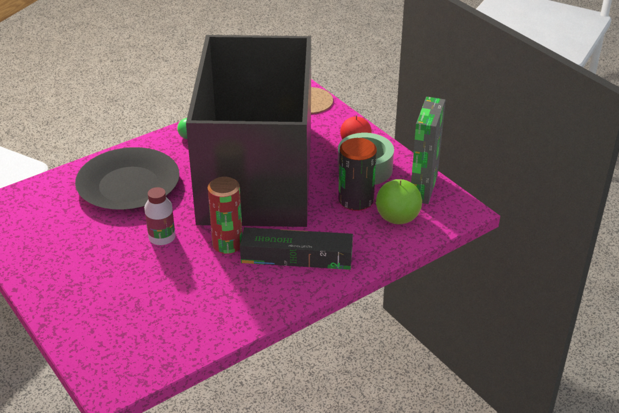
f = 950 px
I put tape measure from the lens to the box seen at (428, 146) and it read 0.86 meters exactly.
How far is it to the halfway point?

0.43 meters

